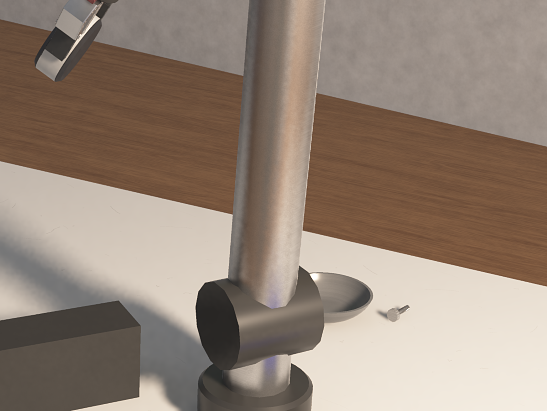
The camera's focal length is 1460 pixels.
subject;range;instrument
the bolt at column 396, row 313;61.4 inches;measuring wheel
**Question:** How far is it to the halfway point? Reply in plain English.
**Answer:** That comes to 30.7 inches.

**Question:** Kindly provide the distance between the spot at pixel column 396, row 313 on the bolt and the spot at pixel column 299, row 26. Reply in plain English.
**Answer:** 18.3 inches

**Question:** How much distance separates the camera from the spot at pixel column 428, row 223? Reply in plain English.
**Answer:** Depth: 149 inches.

